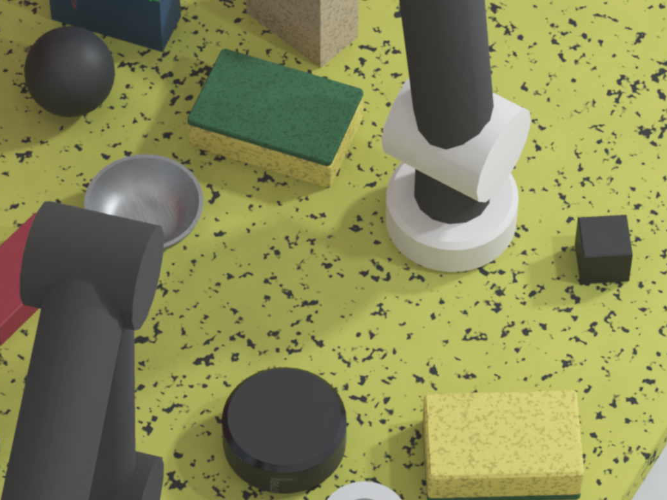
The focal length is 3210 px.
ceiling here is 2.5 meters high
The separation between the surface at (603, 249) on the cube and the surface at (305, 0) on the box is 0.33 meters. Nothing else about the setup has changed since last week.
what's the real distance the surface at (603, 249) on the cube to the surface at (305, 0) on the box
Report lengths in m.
0.33 meters
